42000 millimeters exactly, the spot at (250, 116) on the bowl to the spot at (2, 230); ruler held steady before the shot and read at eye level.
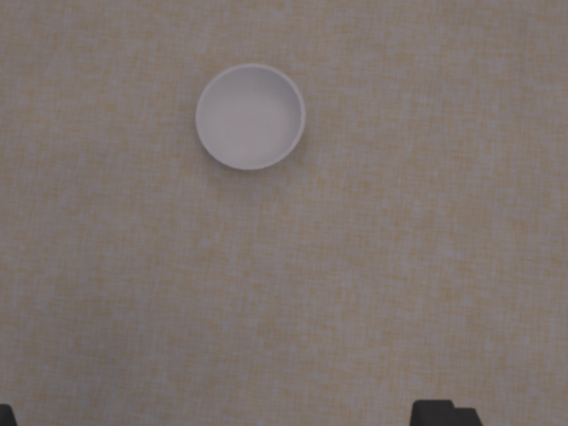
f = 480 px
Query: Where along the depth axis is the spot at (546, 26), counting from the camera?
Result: Approximately 356 millimeters.
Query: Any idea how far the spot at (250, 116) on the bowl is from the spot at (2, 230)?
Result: I think there's been a mix-up: it looks like 202 millimeters, not 42000 millimeters.
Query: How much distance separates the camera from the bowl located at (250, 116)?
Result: Approximately 356 millimeters.
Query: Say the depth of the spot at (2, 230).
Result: Approximately 359 millimeters.
